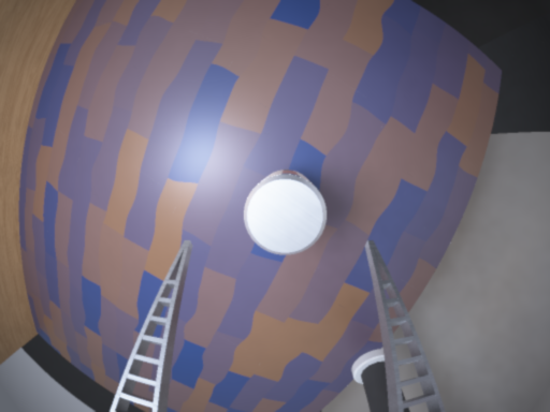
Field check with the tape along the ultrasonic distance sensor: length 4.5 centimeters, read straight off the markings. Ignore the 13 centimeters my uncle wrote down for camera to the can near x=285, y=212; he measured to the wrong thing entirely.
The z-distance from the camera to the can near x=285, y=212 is 20.6 centimeters.
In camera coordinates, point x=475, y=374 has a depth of 27.9 centimeters.
